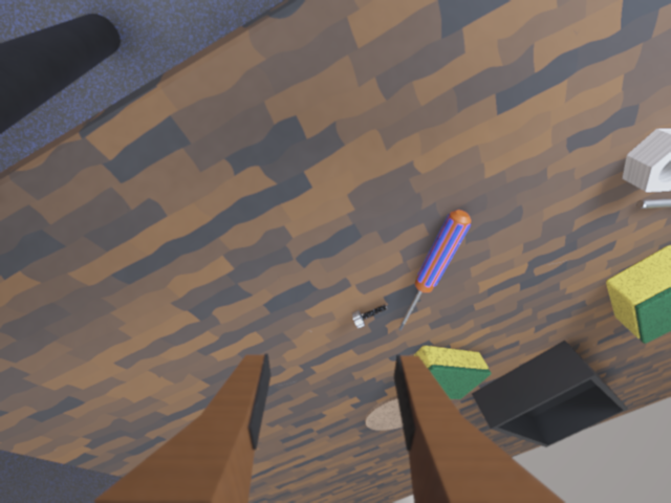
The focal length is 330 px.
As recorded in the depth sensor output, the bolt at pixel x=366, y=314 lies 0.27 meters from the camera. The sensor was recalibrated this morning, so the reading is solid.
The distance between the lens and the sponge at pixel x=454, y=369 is 0.326 meters.
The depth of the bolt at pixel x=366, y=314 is 0.27 meters.
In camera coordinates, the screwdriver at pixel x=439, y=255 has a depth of 0.235 meters.
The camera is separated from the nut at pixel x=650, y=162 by 0.216 meters.
